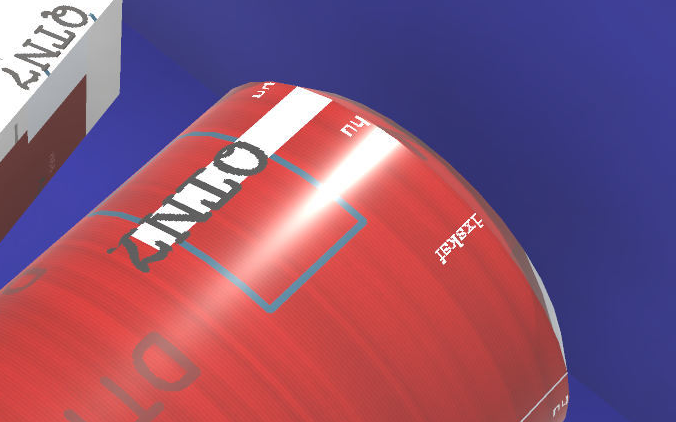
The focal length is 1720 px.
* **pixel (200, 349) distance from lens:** 25.1 centimetres
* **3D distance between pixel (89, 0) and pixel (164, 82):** 8.2 centimetres
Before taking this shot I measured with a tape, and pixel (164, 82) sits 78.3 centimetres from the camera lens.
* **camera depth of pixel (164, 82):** 78.3 centimetres
